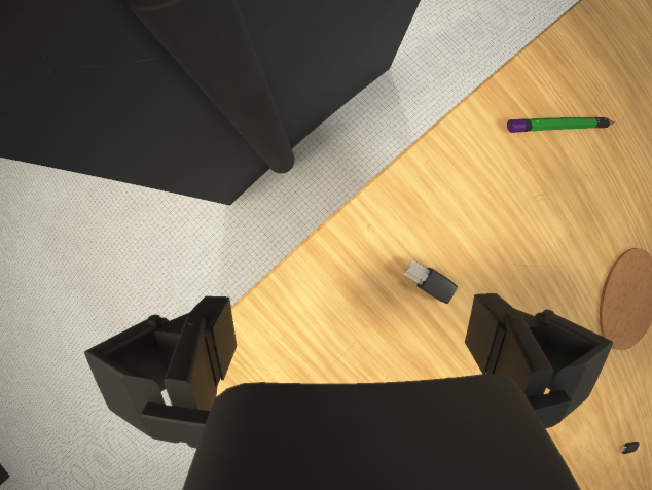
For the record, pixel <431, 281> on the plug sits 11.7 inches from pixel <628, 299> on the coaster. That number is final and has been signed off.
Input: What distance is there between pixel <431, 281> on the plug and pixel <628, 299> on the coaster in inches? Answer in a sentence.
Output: Between pixel <431, 281> on the plug and pixel <628, 299> on the coaster, the distance is 11.7 inches.
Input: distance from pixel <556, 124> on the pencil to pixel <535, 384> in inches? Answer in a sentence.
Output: A straight line from pixel <556, 124> on the pencil to pixel <535, 384> would be 12.3 inches long.
